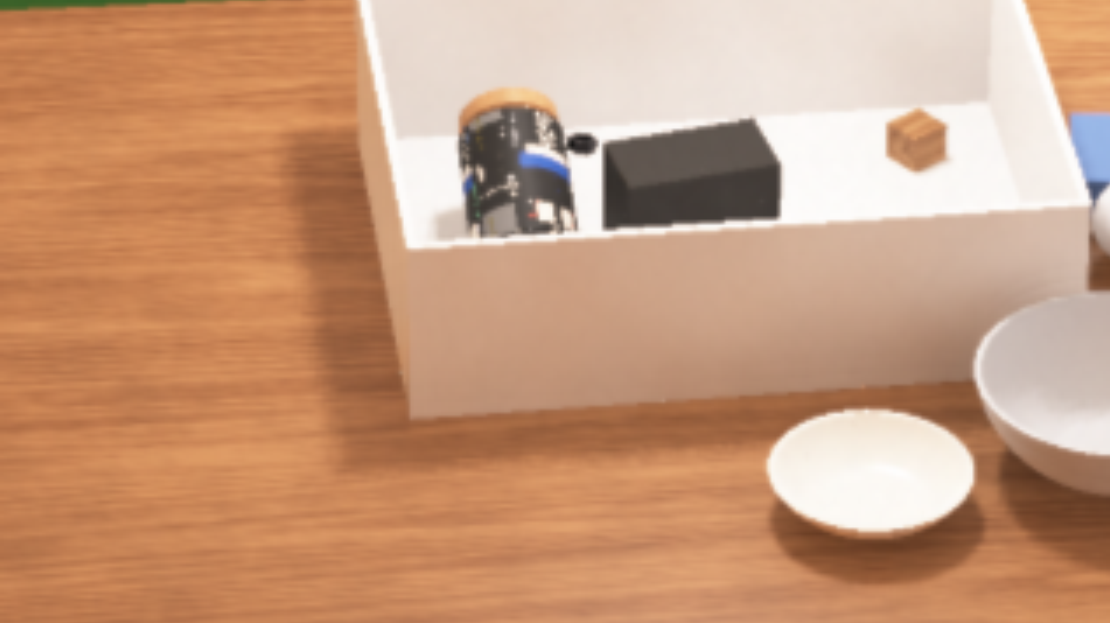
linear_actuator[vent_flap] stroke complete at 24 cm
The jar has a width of 6 cm.
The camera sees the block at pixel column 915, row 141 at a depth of 422 cm.
